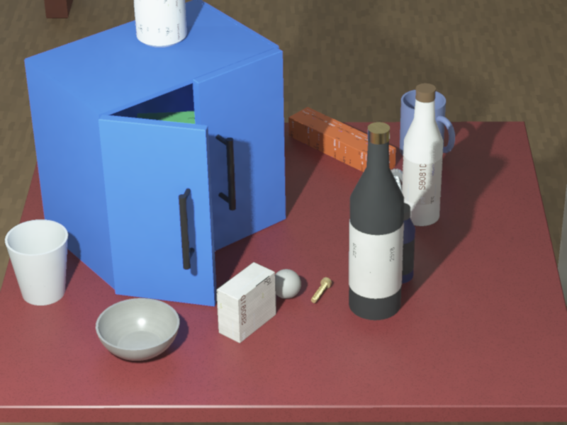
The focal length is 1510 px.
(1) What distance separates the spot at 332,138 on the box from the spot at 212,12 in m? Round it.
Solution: 0.3
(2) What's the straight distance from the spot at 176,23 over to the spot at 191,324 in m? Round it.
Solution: 0.4
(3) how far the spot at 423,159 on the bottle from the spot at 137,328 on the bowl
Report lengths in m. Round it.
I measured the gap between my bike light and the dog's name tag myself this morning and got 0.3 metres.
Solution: 0.5
